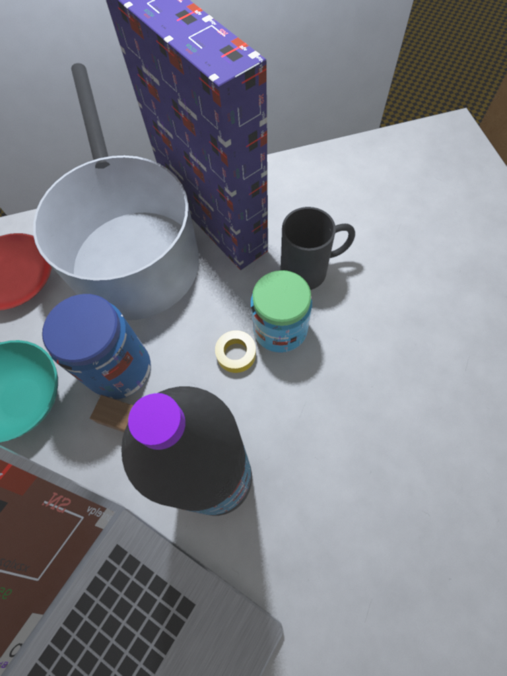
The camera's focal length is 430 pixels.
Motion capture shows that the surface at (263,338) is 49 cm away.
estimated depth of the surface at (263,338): 49 cm
